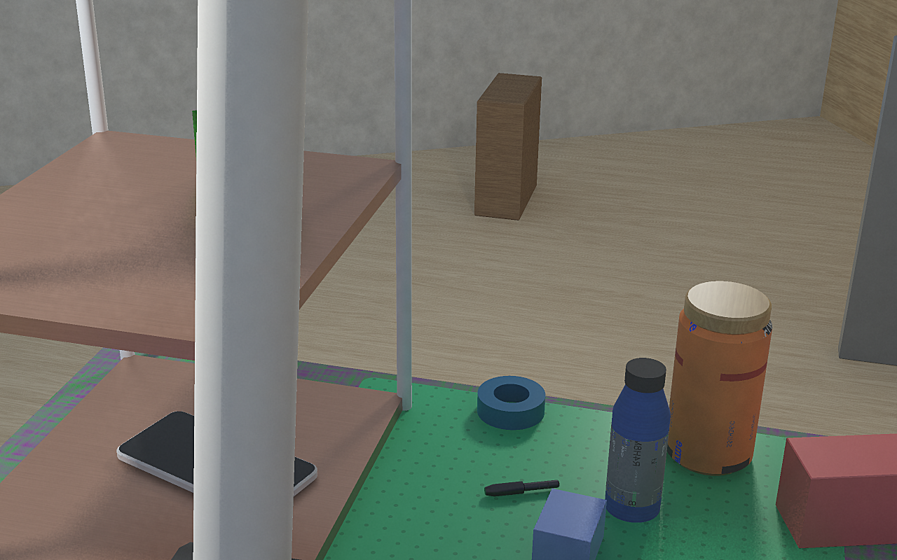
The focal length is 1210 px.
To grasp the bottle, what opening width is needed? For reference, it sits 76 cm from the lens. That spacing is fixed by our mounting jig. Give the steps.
Depth = 76.0 cm, as given
Opposite edges: (610, 437), (667, 442)
Apparent size = √((667 − 610)² + (442 − 437)²) = 57 px
Actual size = depth × apparent size / focal length = 76.0 × 57 / 1210 = 3.6 cm
